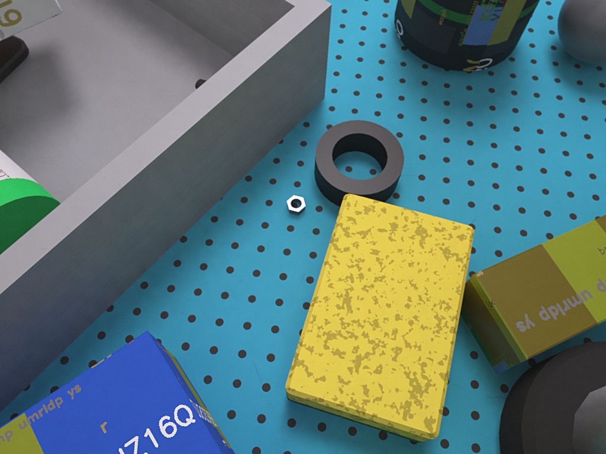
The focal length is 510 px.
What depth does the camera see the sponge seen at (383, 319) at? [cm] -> 24.2 cm
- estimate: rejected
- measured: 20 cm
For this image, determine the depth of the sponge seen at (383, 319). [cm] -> 20 cm
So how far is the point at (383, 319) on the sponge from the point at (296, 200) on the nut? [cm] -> 7.7 cm
